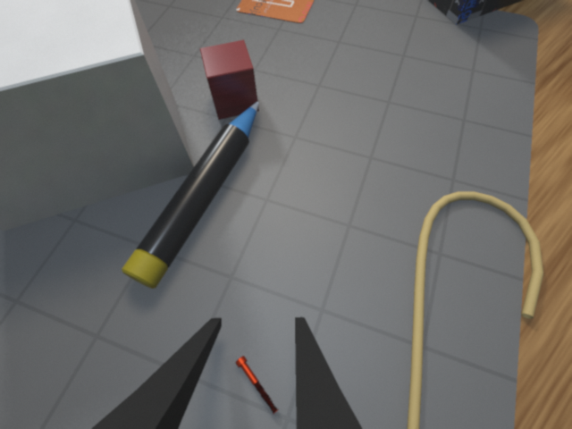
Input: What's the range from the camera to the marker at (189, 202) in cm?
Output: 16.9
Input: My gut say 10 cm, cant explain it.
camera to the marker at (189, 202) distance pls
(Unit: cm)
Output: 16.9
